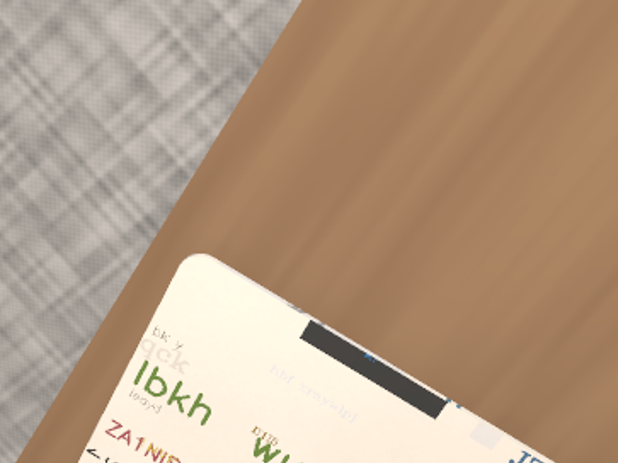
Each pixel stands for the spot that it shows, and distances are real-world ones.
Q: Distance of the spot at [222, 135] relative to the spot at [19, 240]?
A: The Euclidean distance from the spot at [19, 240] to the spot at [222, 135] measures 0.035 metres.
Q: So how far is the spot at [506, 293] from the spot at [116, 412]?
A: Measured in 3D, the distance from the spot at [506, 293] to the spot at [116, 412] is 0.057 metres.
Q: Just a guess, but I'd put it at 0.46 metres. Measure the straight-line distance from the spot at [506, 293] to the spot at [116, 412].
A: Measured in 3D, the distance from the spot at [506, 293] to the spot at [116, 412] is 0.057 metres.
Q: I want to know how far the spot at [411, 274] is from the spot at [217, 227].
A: As the crow flies, the spot at [411, 274] to the spot at [217, 227] is 0.025 metres.
